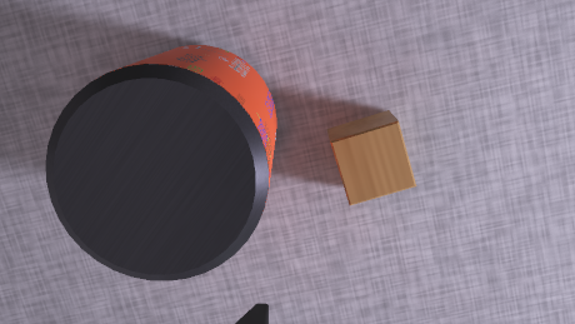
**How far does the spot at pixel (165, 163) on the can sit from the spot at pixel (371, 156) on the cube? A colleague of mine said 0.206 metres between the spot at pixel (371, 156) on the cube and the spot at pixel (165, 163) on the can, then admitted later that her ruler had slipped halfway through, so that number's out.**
Straight-line distance, the spot at pixel (371, 156) on the cube to the spot at pixel (165, 163) on the can: 0.111 metres.

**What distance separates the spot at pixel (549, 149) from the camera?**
The spot at pixel (549, 149) is at a depth of 0.319 metres.

